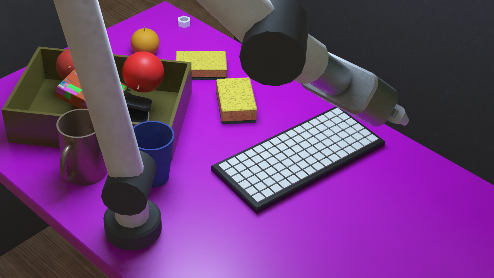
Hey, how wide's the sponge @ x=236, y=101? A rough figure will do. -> 7 centimetres
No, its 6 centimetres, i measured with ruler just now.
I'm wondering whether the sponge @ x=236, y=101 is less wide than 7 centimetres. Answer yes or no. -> Yes
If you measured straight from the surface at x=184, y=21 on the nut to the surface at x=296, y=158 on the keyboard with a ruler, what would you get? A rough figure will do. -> 43 centimetres
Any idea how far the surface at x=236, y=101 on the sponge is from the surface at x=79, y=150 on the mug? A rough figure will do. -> 29 centimetres
